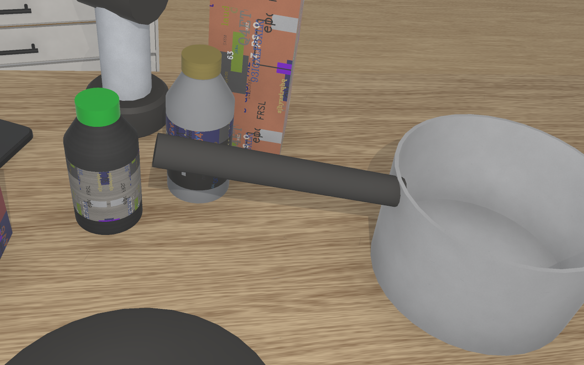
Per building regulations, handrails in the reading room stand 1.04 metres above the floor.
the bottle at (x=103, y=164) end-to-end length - 0.116 metres.
